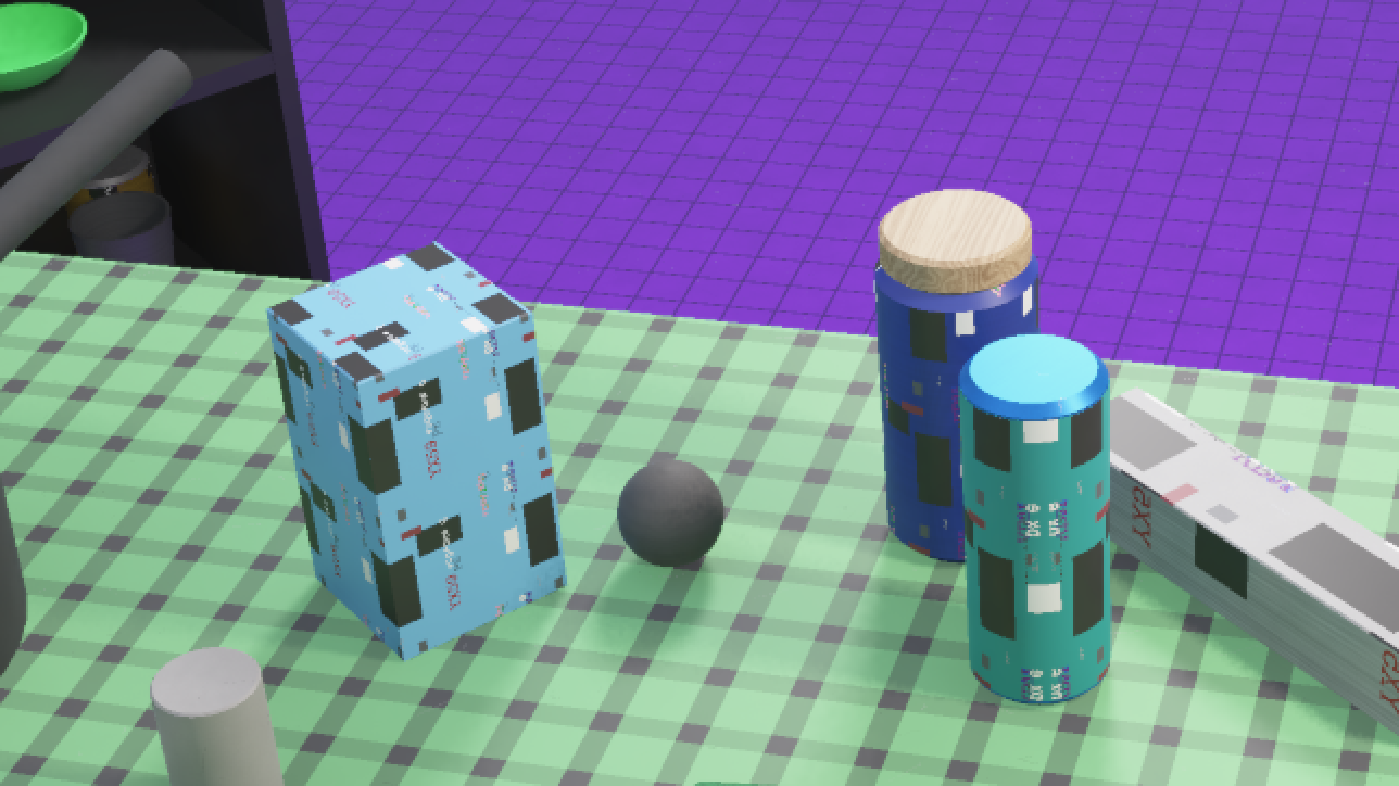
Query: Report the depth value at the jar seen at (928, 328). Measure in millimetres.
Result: 1109 mm
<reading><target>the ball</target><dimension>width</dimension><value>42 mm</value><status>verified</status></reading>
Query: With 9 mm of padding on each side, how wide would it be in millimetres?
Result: 60 mm
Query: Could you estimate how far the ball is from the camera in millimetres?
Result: 1160 mm
